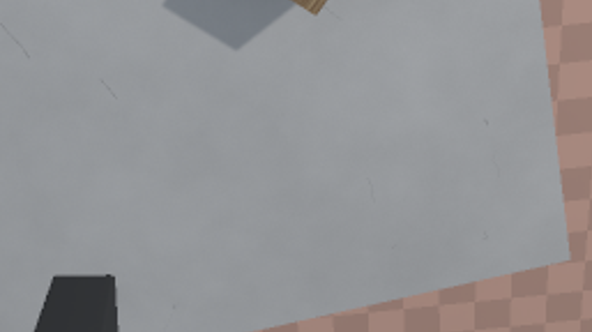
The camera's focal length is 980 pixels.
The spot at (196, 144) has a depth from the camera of 41 cm.
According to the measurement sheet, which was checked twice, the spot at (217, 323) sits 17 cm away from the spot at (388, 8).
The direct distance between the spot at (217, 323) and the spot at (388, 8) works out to 17 cm.
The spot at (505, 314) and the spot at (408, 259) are 6 cm apart.
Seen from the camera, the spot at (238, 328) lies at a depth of 46 cm.
